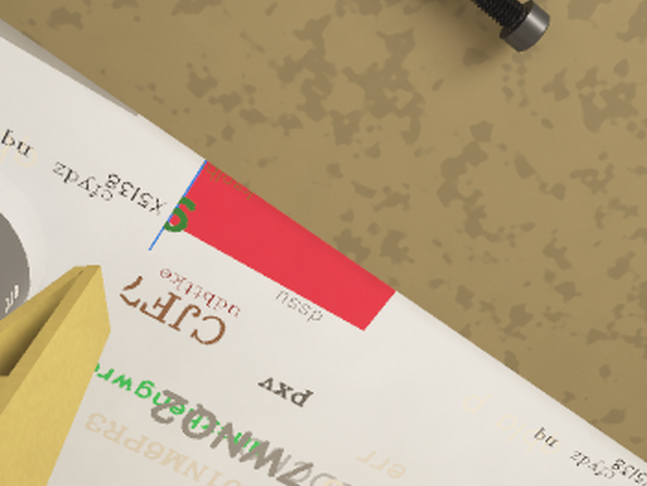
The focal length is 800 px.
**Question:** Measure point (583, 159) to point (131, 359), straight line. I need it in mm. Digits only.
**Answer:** 159

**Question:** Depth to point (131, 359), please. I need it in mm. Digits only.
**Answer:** 273

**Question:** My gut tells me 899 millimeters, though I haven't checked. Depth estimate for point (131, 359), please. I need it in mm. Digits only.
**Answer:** 273

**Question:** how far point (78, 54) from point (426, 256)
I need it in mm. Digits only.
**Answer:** 118

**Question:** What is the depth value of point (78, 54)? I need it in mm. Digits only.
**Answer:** 222

